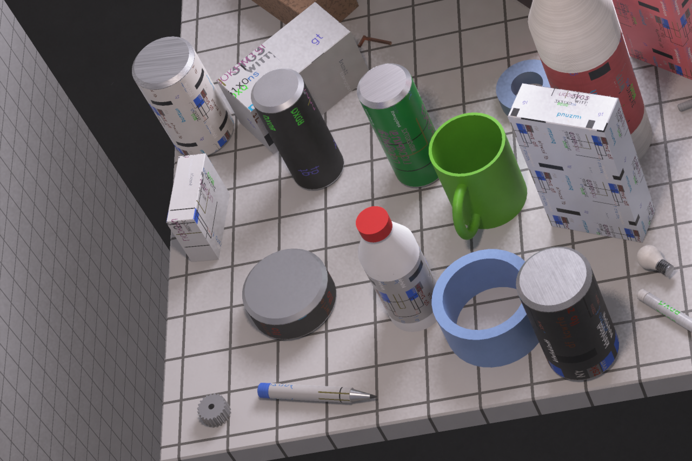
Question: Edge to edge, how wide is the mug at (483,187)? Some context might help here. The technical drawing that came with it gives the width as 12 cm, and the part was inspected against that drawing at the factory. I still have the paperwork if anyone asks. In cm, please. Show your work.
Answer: Real span = 12.0 cm (your figure)
There's nothing to calculate: the width is 12.0 cm.
